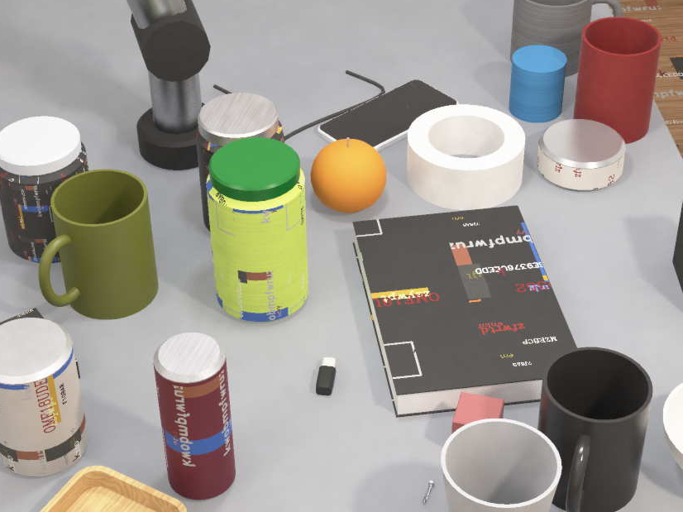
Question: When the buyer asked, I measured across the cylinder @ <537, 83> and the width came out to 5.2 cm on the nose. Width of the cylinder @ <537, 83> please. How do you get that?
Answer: Physical span = 5.2 cm (as stated)
So the width is 5.2 cm.
